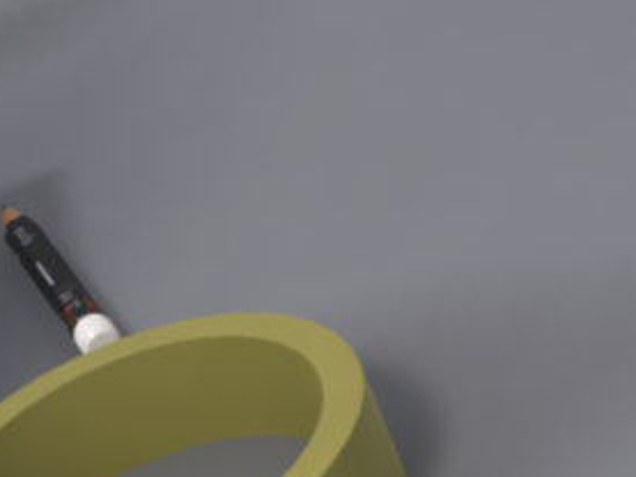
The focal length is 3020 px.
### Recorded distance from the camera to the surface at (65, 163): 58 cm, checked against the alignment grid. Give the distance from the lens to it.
58 cm from the camera.

